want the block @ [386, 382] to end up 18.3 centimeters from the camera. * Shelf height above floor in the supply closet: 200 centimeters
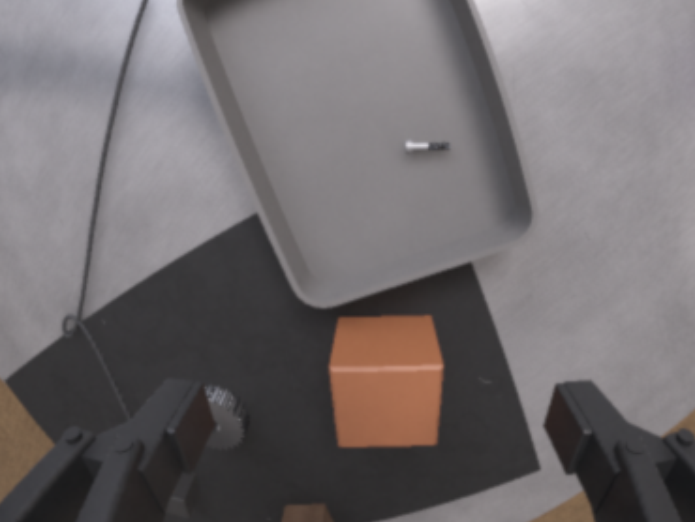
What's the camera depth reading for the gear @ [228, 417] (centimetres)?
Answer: 23.1 centimeters.
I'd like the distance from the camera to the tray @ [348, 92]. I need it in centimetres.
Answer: 17.5 centimeters.
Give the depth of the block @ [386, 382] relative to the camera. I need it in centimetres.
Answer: 17 centimeters.
